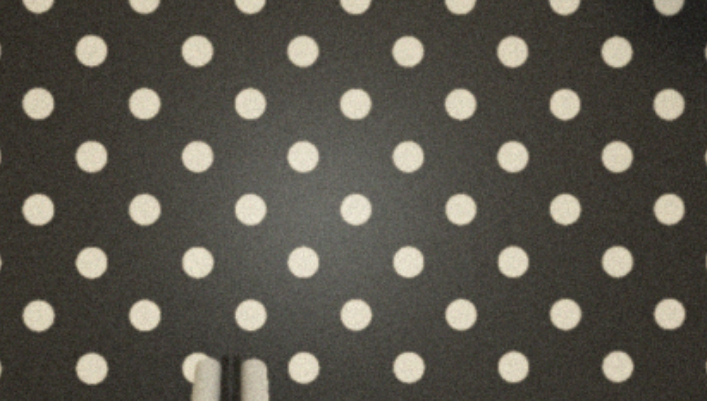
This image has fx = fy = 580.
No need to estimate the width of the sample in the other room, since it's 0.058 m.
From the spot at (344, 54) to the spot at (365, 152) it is 0.031 m.
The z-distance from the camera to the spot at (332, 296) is 0.178 m.
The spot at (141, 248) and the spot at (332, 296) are 0.06 m apart.
